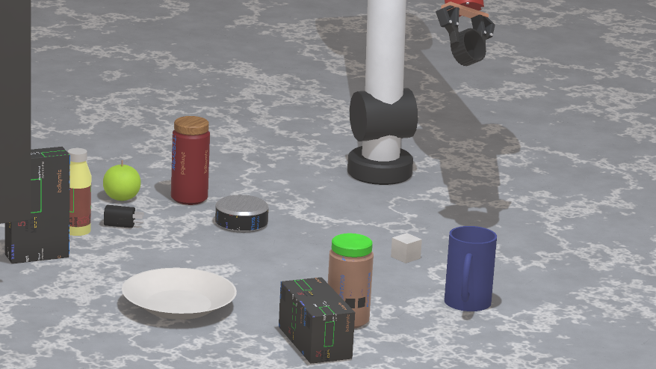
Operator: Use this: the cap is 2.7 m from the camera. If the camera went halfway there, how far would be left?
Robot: 1.35 m.
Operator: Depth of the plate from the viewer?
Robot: 2.62 m.
